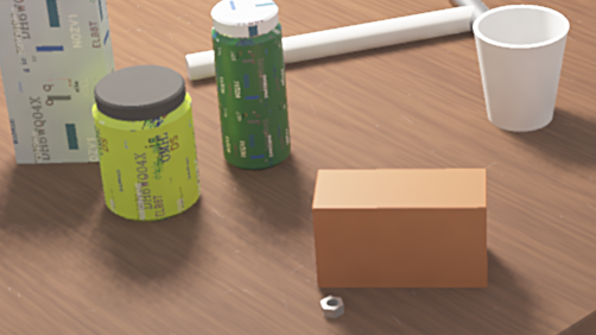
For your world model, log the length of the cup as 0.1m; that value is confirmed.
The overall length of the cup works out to 0.1m.
